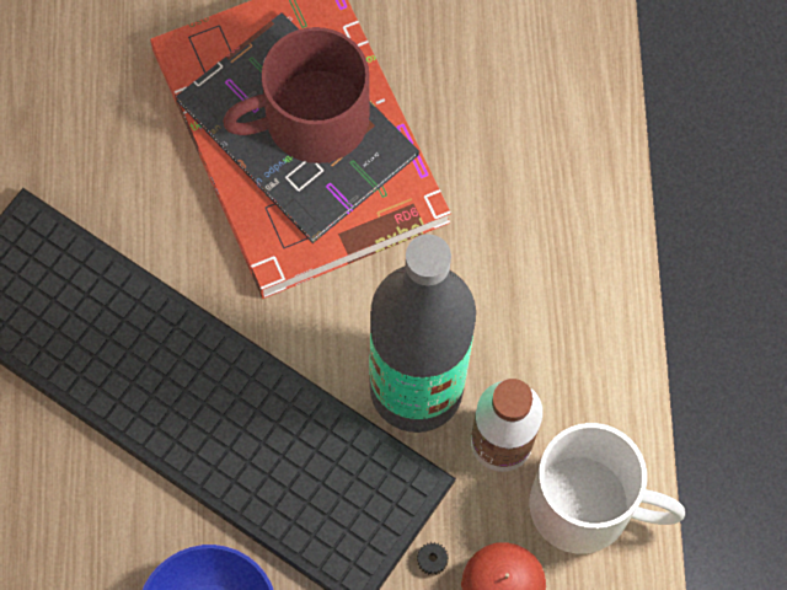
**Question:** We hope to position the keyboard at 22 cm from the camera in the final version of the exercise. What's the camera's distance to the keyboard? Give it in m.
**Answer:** about 1.5 metres

